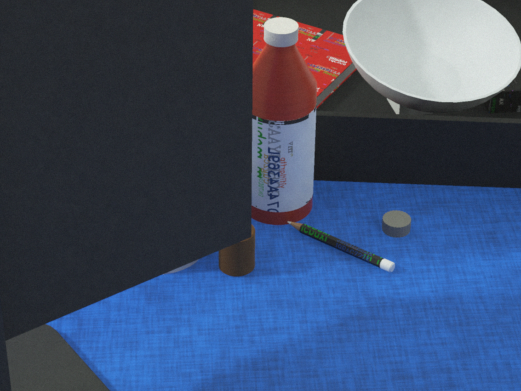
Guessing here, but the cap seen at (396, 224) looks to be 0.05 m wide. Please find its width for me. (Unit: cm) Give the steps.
Distance ≈ 130.8 cm
Endpoints: (382, 222), (410, 225)
Size in the image = √((410 - 382)² + (225 - 222)²) = 28 px
Focal length ≈ 1420 px
Actual size = distance × size in the image / focal length = 130.8 × 28 / 1420 = 2.6 cm
